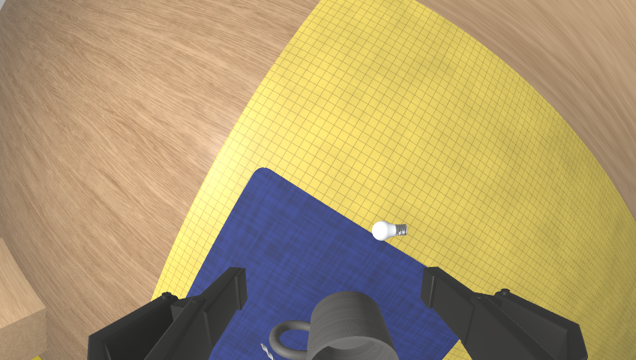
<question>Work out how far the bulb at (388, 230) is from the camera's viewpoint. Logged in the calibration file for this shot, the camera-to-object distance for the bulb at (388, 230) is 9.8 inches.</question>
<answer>9.8 inches</answer>
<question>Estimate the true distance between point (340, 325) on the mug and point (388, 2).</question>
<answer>13.6 inches</answer>
